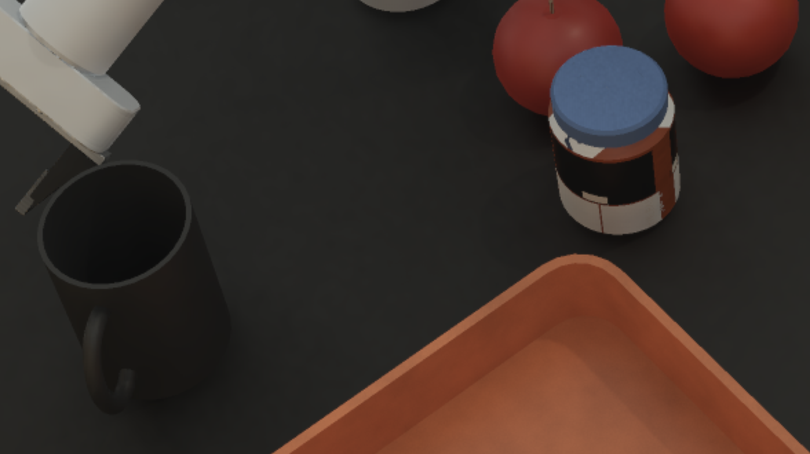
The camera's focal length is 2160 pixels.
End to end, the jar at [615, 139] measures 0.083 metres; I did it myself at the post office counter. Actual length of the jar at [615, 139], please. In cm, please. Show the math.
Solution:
Real size ≈ 8.3 cm (your figure)
No estimate is needed, so the answer is 8.3 cm.
